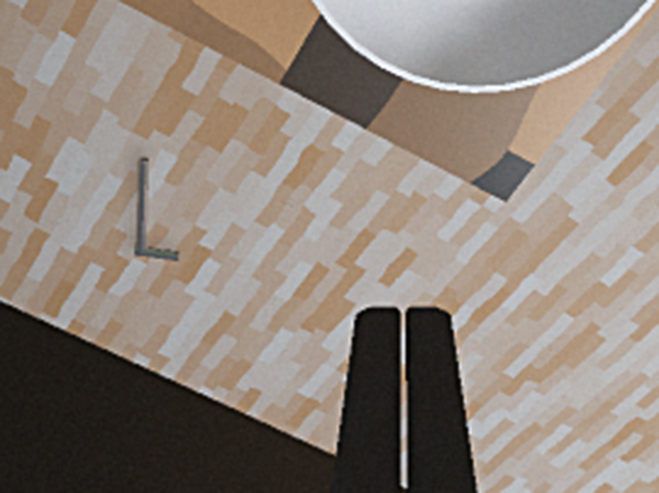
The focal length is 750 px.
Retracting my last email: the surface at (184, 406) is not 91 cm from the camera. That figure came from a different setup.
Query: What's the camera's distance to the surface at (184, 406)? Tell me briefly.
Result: Approximately 70.8 cm.
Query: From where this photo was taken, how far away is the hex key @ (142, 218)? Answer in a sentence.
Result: I'd say 44.6 cm.
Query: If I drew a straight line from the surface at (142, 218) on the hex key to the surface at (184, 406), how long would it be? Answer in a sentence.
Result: It comes to 30.6 cm.
